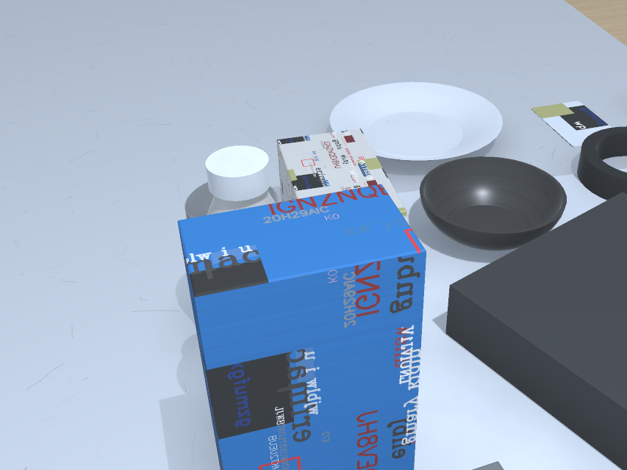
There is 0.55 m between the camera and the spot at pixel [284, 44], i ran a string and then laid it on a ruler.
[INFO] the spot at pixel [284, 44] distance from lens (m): 0.55
